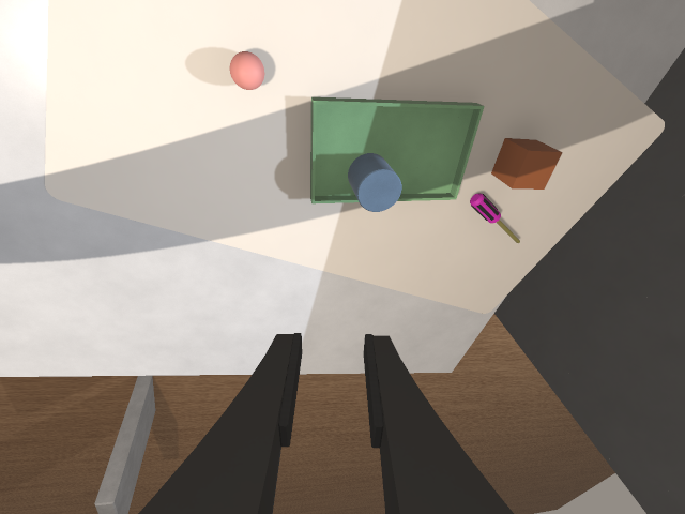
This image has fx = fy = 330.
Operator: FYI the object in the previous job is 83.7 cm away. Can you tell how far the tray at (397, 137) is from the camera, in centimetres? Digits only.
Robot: 33.3
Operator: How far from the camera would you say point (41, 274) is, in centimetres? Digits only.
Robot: 35.1
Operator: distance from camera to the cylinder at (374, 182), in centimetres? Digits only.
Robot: 30.7
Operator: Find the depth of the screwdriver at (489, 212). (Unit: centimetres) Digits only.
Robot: 39.4
